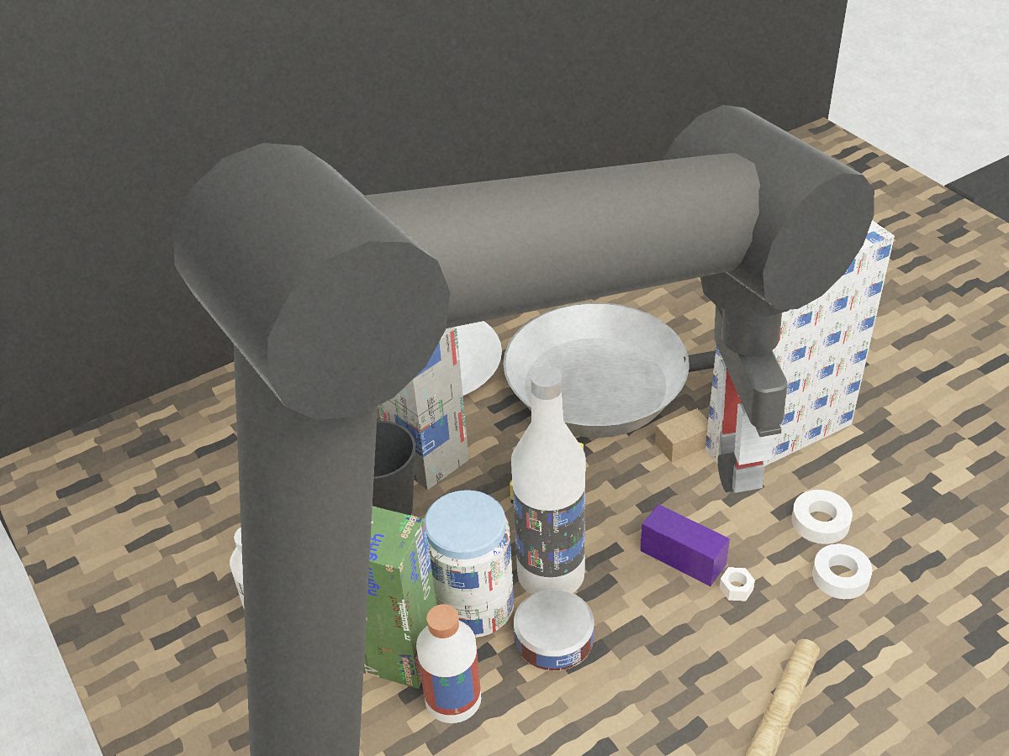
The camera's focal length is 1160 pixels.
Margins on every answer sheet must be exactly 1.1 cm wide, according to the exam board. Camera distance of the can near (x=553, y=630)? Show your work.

True size ≈ 8.3 cm
Edges: (514, 630), (594, 630)
Size in pixels = 594 − 514 = 80 px
Depth = focal length × true size ÷ size in pixels = 1160 × 8.3 ÷ 80 = 120.3 cm
